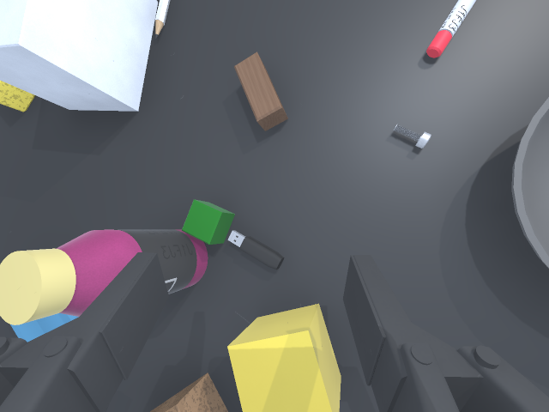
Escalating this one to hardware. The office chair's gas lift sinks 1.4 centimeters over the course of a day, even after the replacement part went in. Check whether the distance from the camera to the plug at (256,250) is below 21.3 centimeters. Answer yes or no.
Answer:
yes
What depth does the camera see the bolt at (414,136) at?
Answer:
15.8 centimeters
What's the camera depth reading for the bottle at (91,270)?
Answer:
11.7 centimeters
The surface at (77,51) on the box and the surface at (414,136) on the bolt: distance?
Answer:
24.2 centimeters
